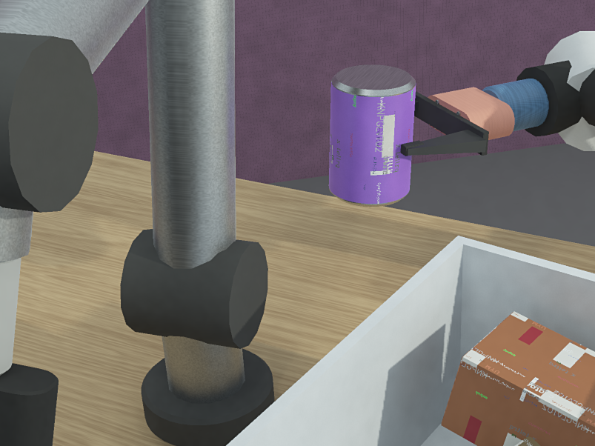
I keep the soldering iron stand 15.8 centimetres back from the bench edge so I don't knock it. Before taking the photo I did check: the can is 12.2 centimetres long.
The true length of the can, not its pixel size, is 12.2 centimetres.
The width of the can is 7 centimetres.
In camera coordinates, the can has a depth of 98.7 centimetres.
